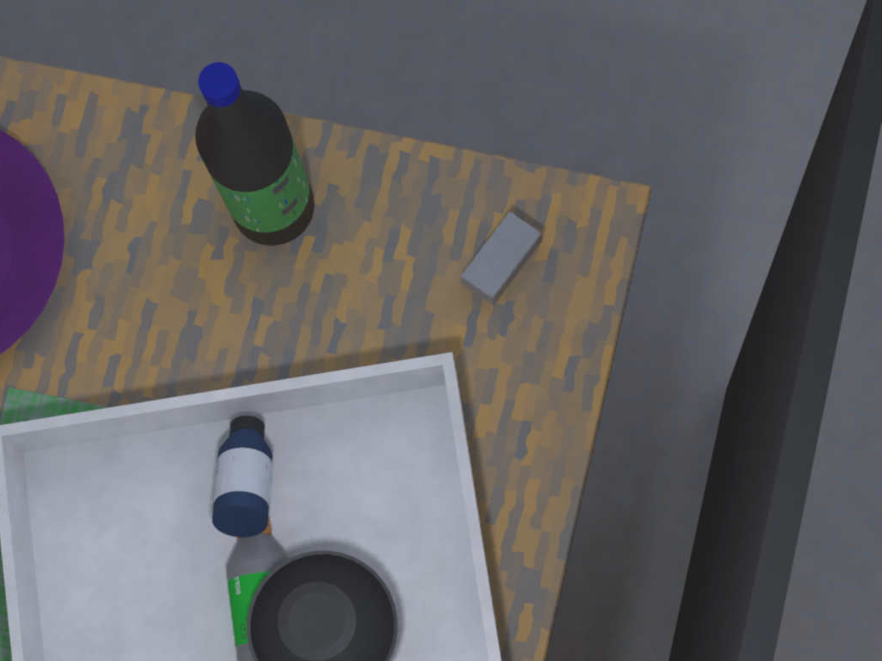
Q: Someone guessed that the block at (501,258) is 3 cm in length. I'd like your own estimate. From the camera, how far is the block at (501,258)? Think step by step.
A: True size ≈ 7.7 cm
Opposite edges: (475, 292), (527, 223)
Size in pixels = √((527 - 475)² + (292 - 223)²) = 86 px
Focal length ≈ 1990 px
Distance = focal length × true size / size in pixels = 1990 × 7.7 / 86 = 178.2 cm
